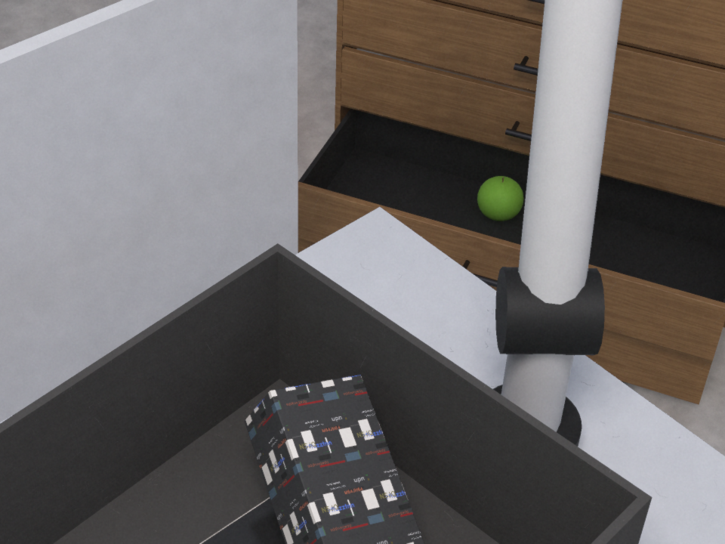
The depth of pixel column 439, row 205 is 91 in.
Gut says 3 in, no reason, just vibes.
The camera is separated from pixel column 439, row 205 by 91 in.
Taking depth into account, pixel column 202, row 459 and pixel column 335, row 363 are 6 in apart.
